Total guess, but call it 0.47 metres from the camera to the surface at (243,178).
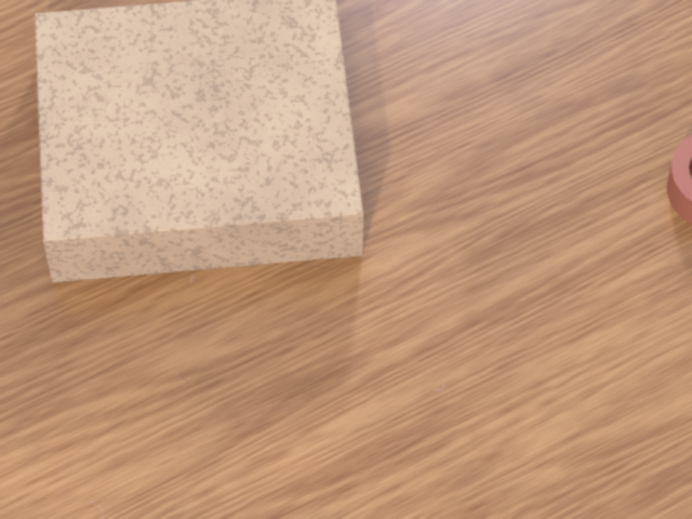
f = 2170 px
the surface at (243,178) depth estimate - 1.06 metres
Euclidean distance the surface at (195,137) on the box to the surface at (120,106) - 0.042 metres
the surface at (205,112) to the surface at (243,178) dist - 0.044 metres
